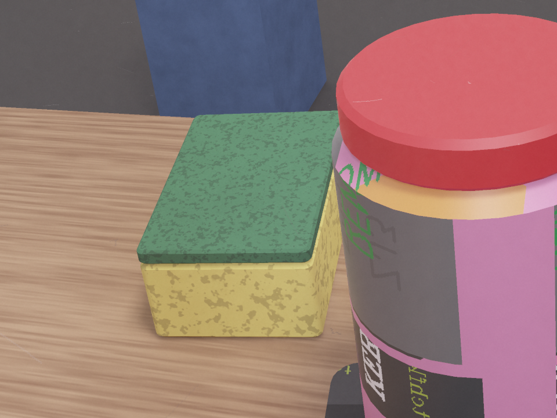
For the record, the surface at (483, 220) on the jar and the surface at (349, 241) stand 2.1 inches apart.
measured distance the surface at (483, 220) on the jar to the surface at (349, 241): 2.1 inches.
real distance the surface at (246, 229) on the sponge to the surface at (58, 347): 3.9 inches.
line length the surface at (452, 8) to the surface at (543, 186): 99.7 inches.
